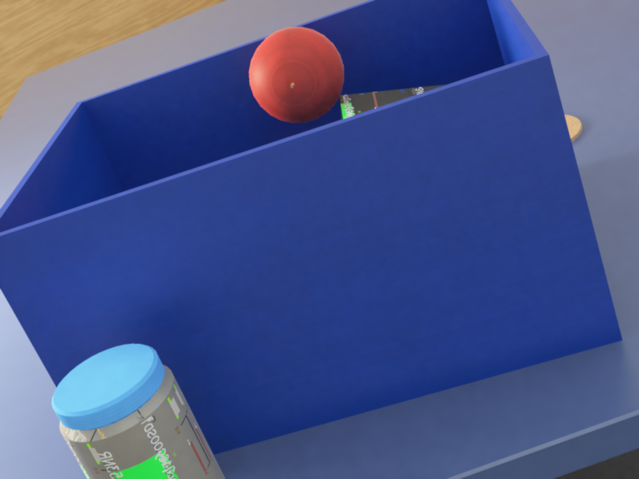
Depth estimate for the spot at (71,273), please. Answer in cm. 68.7cm.
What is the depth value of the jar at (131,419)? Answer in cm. 61.5cm.
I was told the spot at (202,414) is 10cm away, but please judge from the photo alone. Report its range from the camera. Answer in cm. 73.8cm.
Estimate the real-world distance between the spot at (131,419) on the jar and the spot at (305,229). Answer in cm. 16.9cm.
